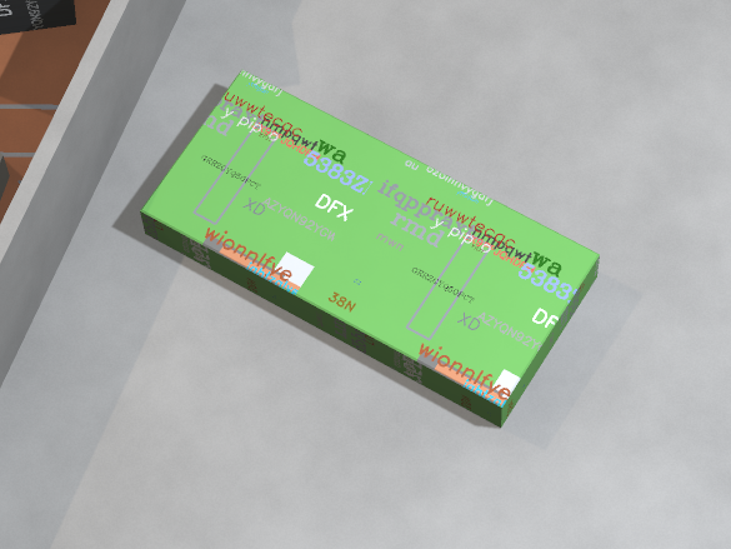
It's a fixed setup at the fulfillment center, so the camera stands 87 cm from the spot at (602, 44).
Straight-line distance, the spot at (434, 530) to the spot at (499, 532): 2 cm.
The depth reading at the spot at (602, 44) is 87 cm.
